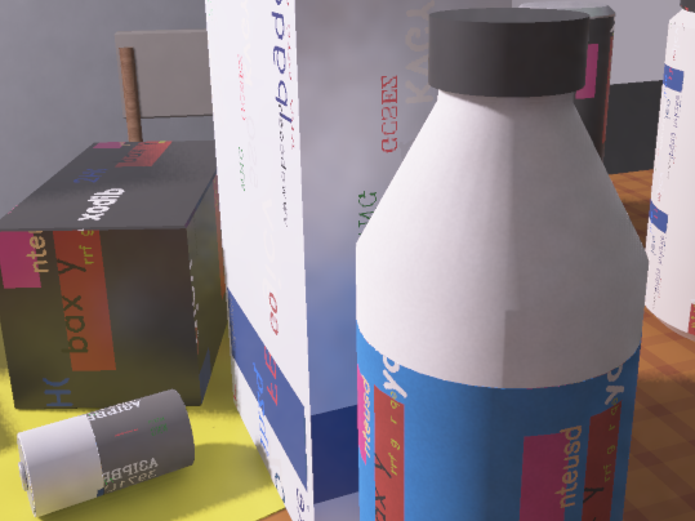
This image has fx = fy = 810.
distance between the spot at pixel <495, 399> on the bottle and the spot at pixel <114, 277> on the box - 18.4 cm
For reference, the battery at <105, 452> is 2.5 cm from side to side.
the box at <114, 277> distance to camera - 29.1 cm
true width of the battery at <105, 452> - 2.5 cm
